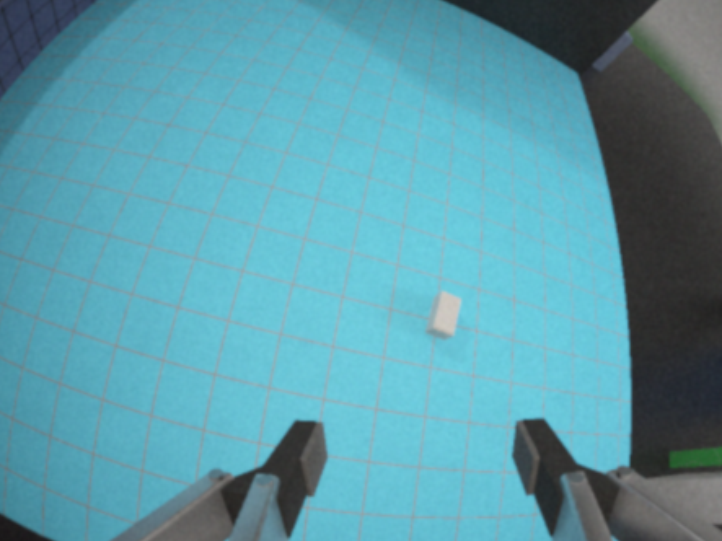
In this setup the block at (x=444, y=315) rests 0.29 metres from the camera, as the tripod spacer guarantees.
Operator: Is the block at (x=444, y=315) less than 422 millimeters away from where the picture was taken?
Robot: yes
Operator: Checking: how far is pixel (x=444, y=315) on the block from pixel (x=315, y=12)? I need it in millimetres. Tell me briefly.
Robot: 435 millimeters
